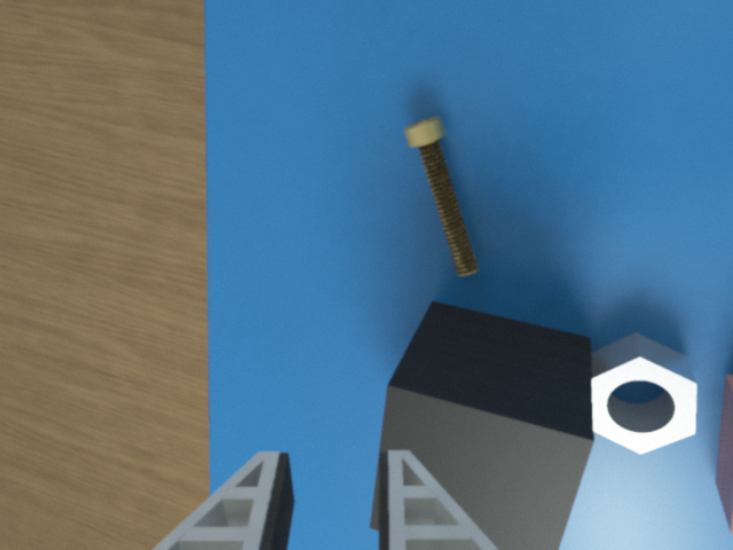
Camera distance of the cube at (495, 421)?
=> ~15.7 centimeters
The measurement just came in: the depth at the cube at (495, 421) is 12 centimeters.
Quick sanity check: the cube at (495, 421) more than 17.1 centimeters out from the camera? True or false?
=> false
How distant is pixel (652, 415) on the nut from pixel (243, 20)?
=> ~14.8 centimeters
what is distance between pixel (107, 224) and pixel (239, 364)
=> ~78.3 centimeters
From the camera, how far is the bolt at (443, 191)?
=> ~14.2 centimeters
